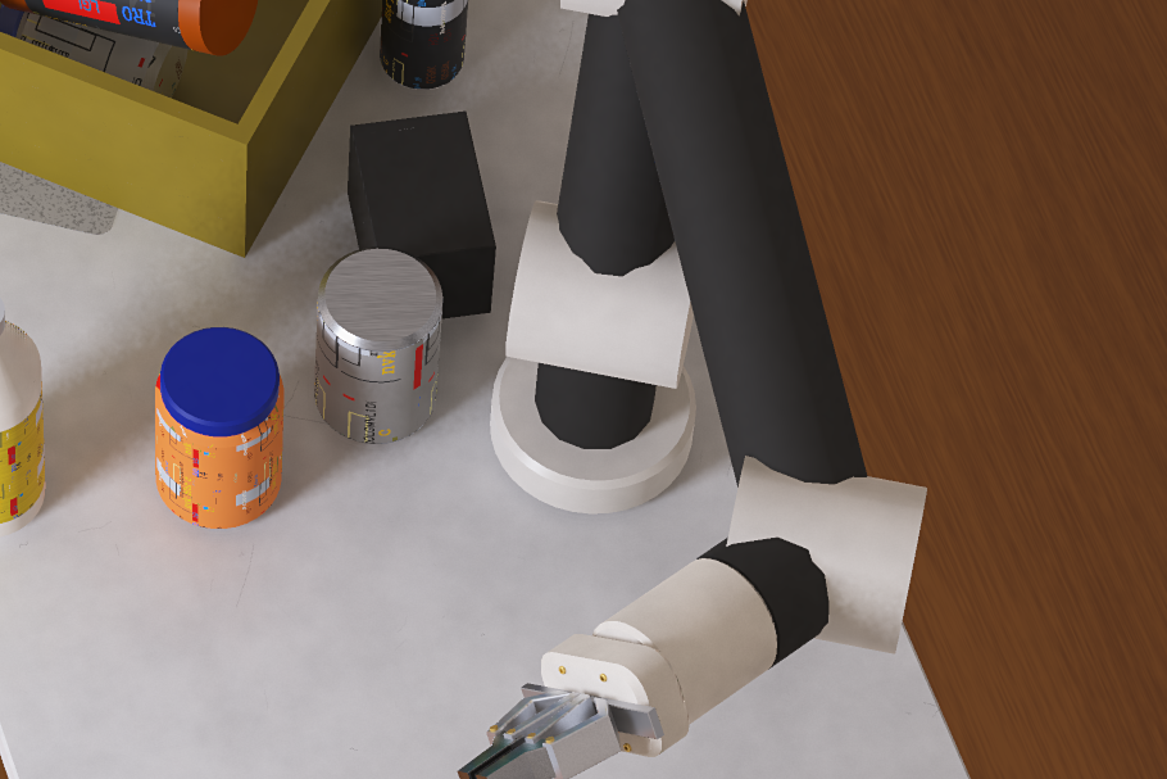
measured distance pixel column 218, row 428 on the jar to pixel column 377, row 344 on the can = 11 cm
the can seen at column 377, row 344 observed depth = 349 cm
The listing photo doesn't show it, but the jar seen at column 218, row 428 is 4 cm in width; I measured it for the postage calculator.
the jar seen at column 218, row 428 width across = 4 cm
